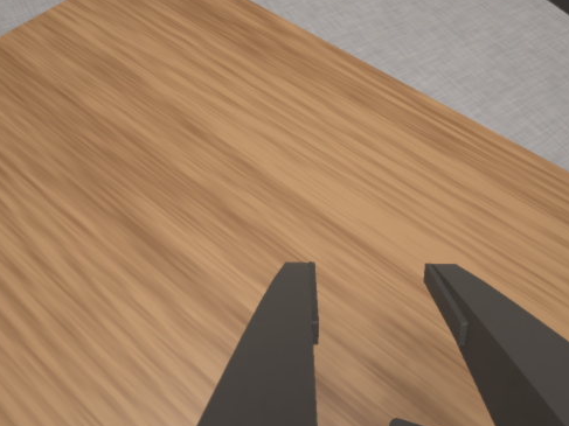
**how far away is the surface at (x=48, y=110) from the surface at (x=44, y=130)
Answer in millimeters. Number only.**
16

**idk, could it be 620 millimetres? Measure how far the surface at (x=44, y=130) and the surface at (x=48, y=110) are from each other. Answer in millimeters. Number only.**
16

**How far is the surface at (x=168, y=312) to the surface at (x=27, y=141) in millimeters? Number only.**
137

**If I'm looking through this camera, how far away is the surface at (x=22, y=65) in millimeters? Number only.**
310

